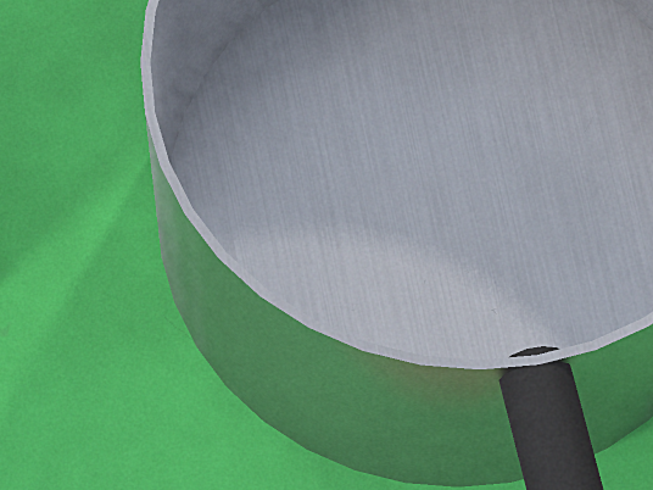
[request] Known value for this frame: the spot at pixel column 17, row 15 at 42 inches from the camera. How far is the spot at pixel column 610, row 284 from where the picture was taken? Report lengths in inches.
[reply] 40.8 inches
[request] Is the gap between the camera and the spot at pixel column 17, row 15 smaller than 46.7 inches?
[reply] Yes
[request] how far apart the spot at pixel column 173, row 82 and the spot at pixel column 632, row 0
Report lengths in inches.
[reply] 5.3 inches
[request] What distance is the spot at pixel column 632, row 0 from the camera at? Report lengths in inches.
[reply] 41.8 inches
